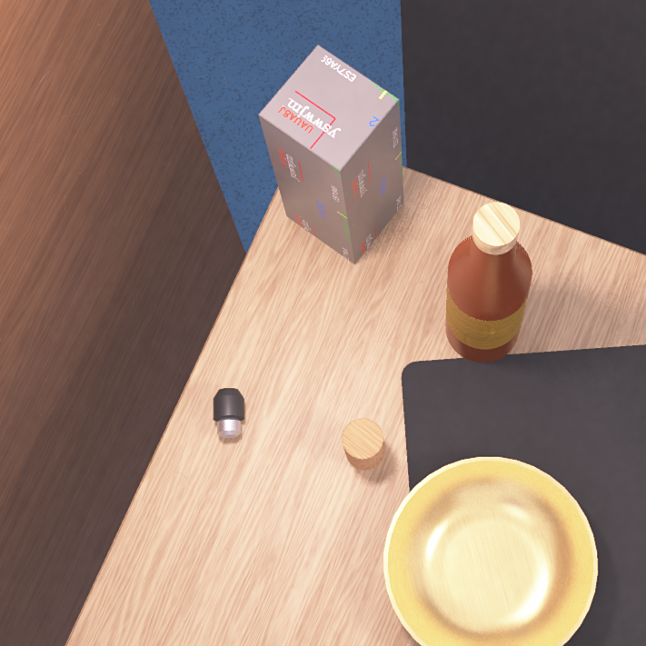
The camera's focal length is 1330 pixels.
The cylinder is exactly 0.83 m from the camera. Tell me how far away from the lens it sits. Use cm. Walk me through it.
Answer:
Distance from the camera = 83.0 cm (your figure)
So the depth is 83.0 cm.
